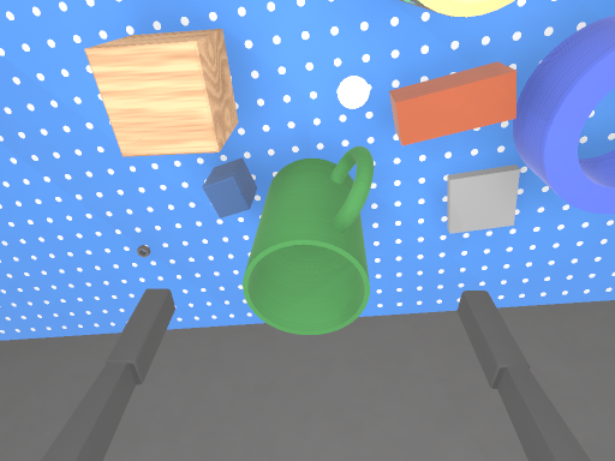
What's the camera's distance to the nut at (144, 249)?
34 centimetres.
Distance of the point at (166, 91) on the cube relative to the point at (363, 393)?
64.6 centimetres.
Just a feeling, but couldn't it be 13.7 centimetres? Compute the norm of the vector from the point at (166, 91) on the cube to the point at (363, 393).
64.6 centimetres.
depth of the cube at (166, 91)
20.8 centimetres.
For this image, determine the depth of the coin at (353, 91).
25.9 centimetres.
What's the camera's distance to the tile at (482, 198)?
29.2 centimetres.
